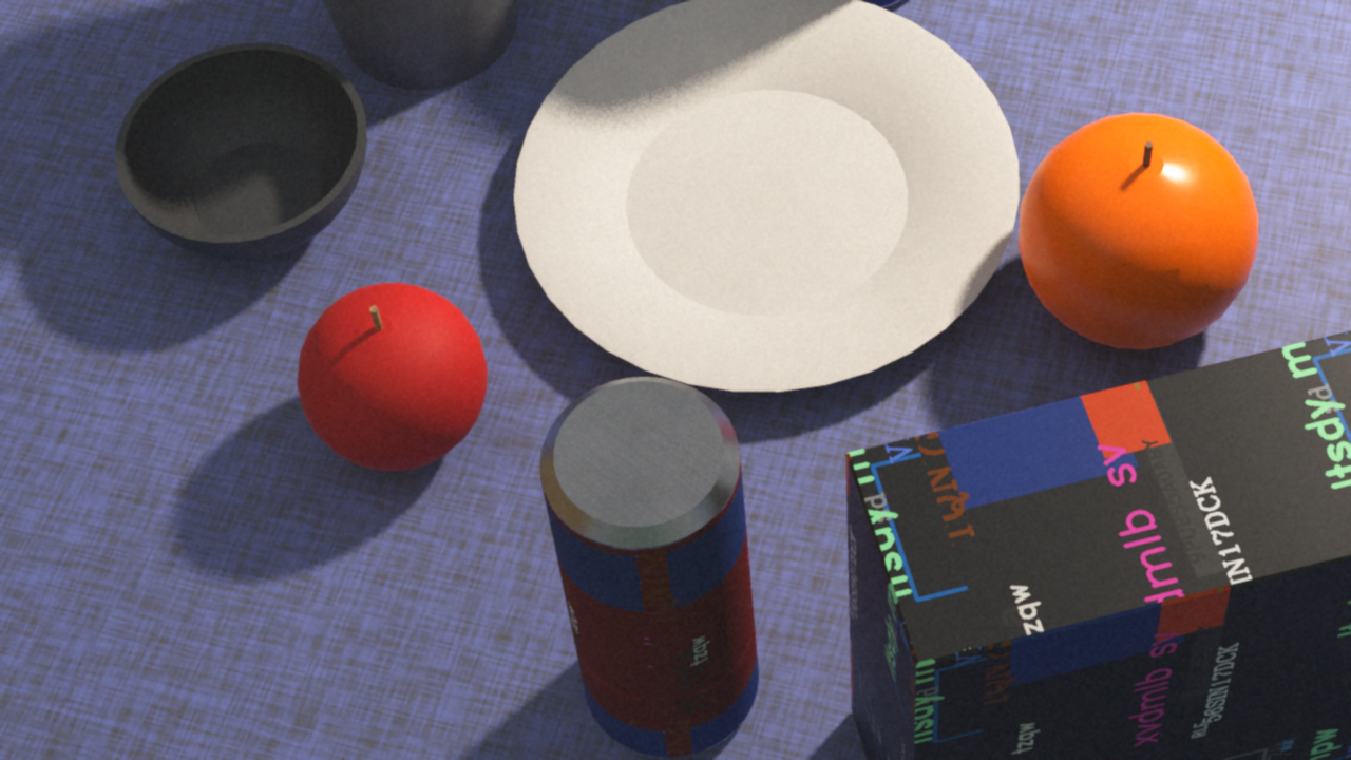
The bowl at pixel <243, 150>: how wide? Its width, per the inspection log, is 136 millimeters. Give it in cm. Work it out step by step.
Real size ≈ 13.6 cm (from the question)
There's nothing to calculate: the width is 13.6 cm.
